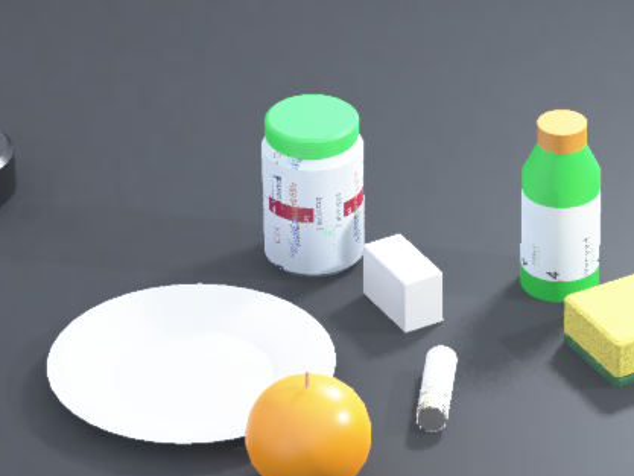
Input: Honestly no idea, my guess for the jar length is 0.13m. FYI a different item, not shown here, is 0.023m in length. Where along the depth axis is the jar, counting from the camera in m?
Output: 2.54
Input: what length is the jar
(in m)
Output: 0.11
